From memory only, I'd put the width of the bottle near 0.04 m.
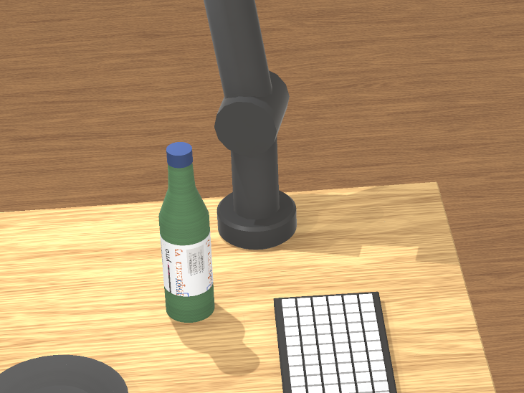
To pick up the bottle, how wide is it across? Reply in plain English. Around 0.06 m across.
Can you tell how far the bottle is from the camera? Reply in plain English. I'd estimate 2.23 m.
